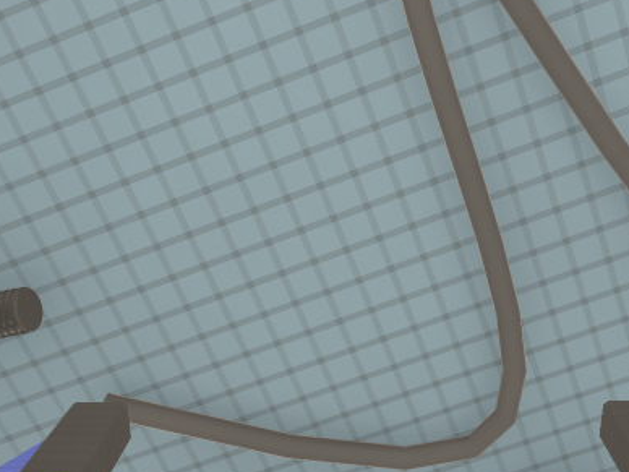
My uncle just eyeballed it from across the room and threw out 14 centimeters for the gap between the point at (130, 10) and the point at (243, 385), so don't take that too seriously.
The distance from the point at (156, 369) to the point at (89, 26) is 9.1 centimeters.
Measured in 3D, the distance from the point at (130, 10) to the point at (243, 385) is 10.2 centimeters.
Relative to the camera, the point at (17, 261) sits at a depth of 17.8 centimeters.
